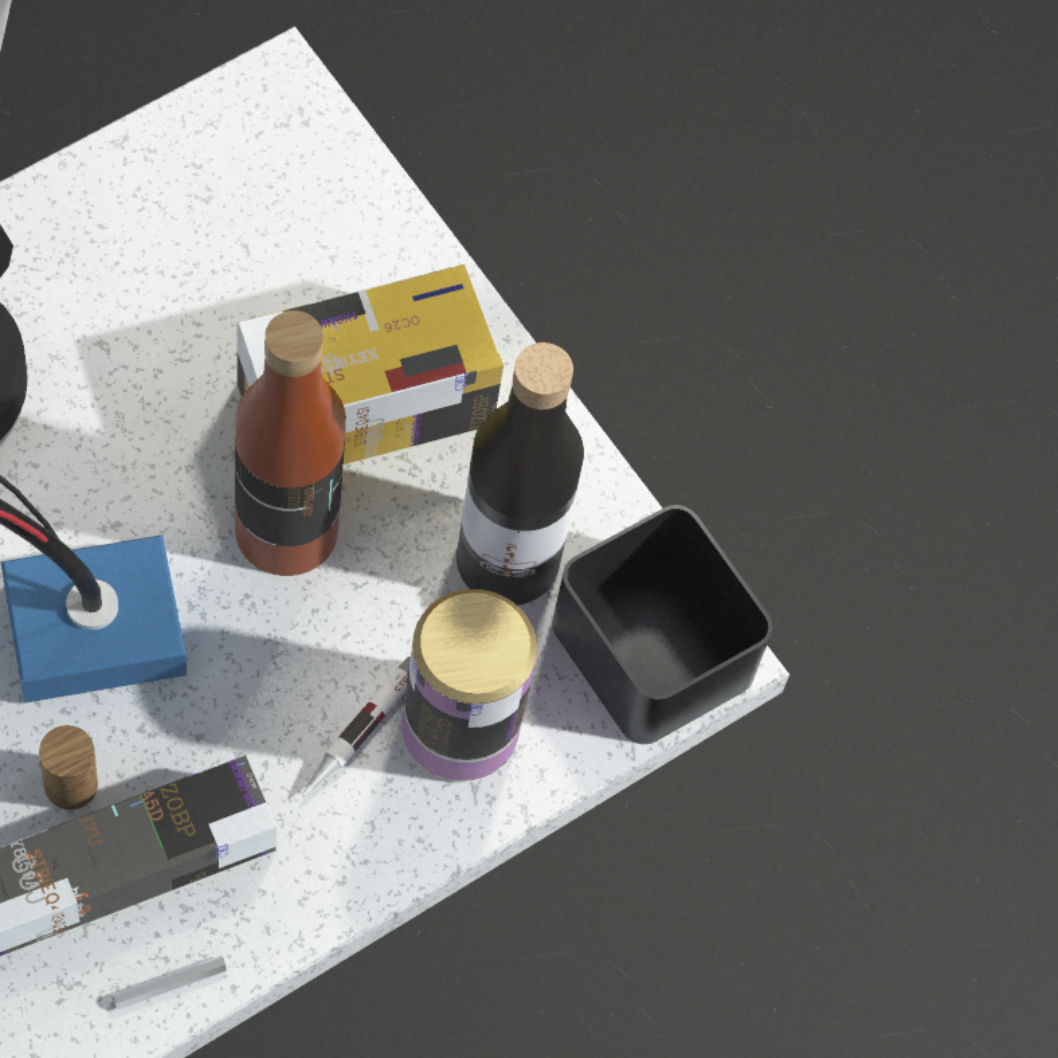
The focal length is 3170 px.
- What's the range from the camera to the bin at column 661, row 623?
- Approximately 1.81m.
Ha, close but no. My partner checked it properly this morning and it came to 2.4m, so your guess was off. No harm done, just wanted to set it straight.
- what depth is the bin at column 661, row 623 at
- The camera is 2.4m from the bin at column 661, row 623.
